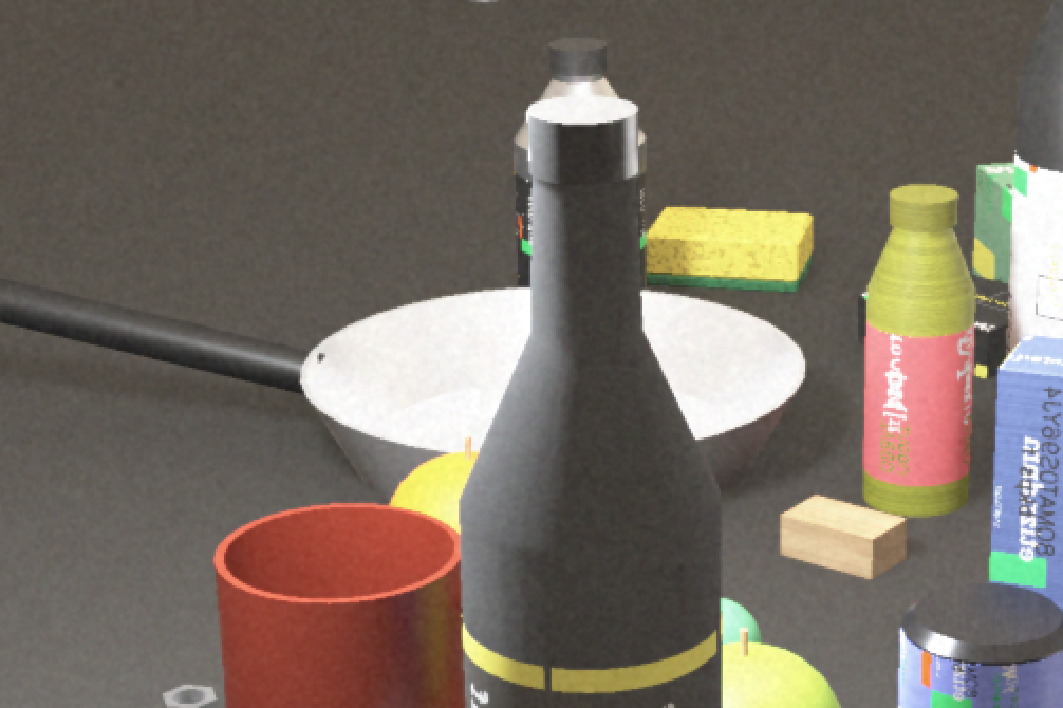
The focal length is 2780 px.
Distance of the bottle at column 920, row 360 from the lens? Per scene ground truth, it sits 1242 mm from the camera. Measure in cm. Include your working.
Distance ≈ 124.2 cm (given)
So the depth is 124.2 cm.
